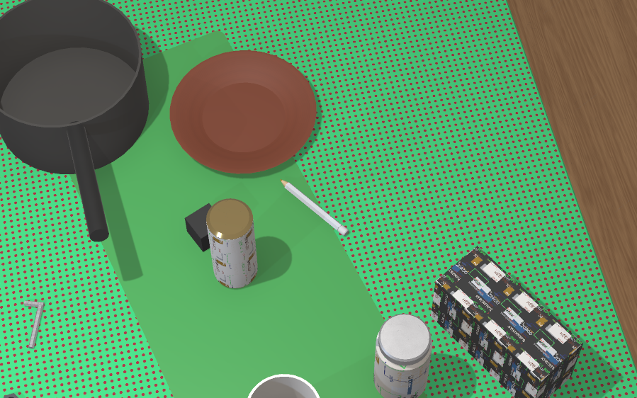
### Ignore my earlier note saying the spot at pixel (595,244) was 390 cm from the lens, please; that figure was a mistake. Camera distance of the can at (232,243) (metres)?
1.68 metres.

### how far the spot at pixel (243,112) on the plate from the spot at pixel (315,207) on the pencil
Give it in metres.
0.17 metres.

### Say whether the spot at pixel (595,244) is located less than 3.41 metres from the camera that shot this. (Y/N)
Y.

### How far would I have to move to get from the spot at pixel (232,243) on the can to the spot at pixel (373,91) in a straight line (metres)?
0.35 metres.

